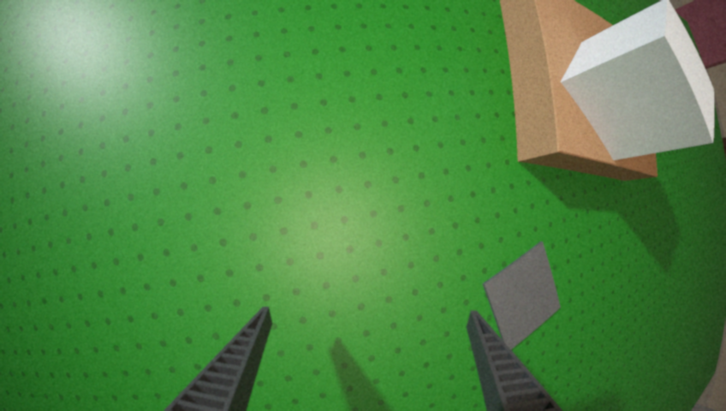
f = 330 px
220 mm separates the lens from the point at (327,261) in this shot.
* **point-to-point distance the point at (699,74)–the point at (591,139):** 116 mm
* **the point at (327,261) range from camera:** 220 mm
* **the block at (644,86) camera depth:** 160 mm
